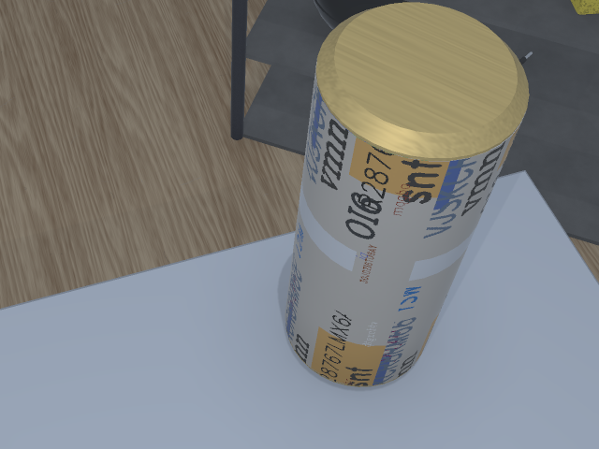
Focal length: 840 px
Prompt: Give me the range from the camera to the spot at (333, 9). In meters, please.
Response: 1.169 m

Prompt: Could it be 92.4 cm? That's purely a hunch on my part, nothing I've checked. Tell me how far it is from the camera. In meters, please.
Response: 1.169 m

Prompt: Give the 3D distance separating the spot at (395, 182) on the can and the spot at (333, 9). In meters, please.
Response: 1.009 m

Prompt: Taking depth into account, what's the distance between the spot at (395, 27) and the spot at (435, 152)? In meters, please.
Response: 0.039 m

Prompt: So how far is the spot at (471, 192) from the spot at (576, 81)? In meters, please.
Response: 1.003 m

